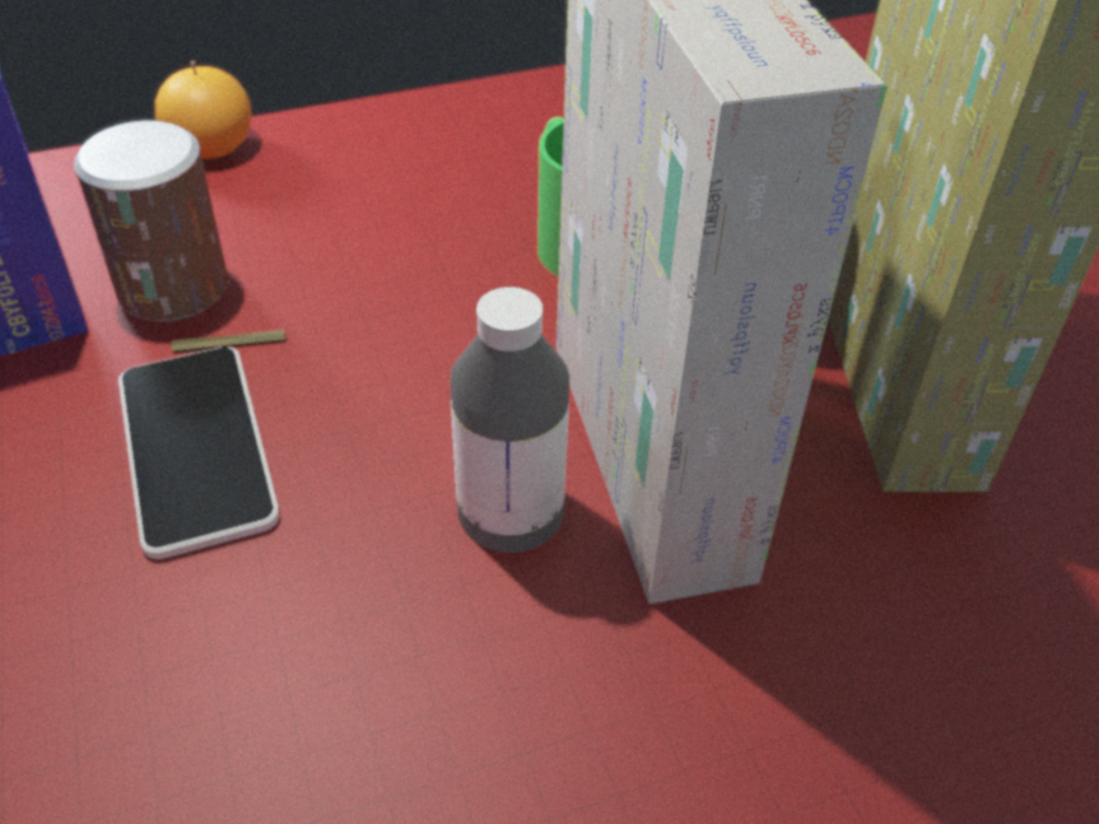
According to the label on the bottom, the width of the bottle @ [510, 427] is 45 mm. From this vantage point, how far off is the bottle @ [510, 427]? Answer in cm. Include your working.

Physical size ≈ 4.5 cm (your figure)
Opposite edges: (452, 420), (567, 420)
Size in pixels = 567 − 452 = 115 px
Focal length ≈ 1090 px
Depth = focal length × physical size ÷ size in pixels = 1090 × 4.5 ÷ 115 = 42.7 cm
